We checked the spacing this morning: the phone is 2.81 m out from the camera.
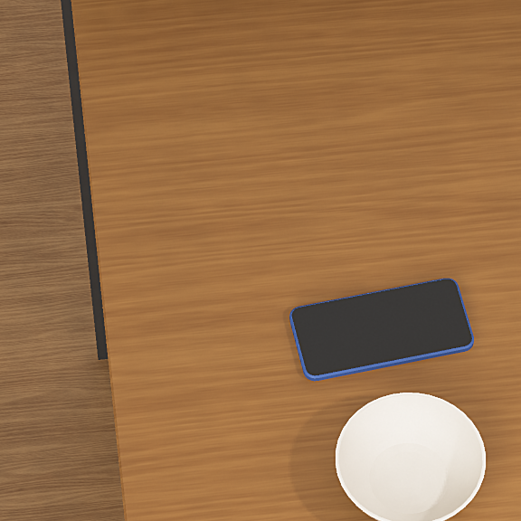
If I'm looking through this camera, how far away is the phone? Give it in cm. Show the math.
Depth = 281.0 cm (as stated)
Answer: 281.0 cm
